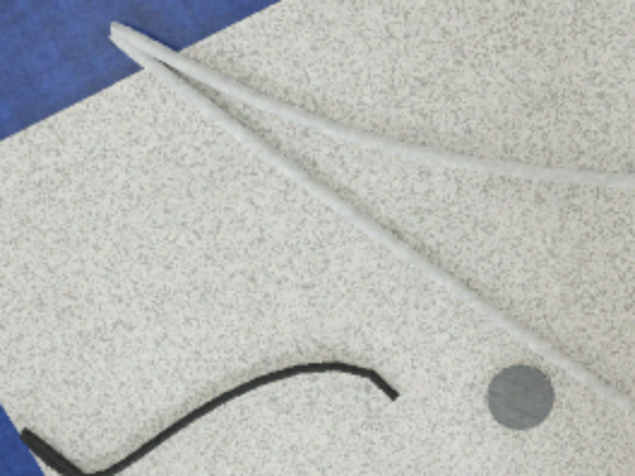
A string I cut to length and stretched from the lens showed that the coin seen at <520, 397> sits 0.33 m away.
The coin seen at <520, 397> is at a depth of 0.33 m.
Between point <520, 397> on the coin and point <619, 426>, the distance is 0.035 m.
